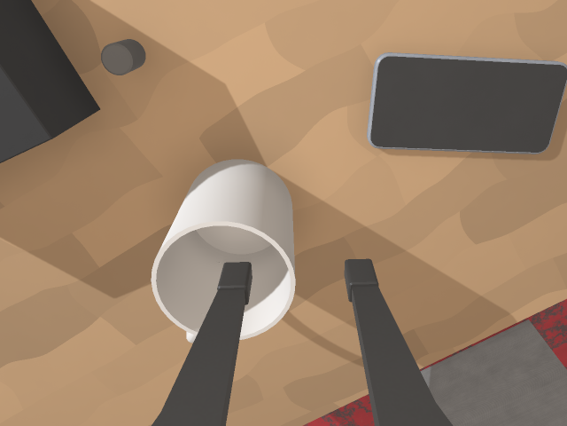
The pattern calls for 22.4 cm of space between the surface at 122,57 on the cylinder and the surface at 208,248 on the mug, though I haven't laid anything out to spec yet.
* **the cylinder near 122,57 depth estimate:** 31.3 cm
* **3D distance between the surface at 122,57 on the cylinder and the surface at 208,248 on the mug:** 16.6 cm
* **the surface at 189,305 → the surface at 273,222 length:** 8.7 cm
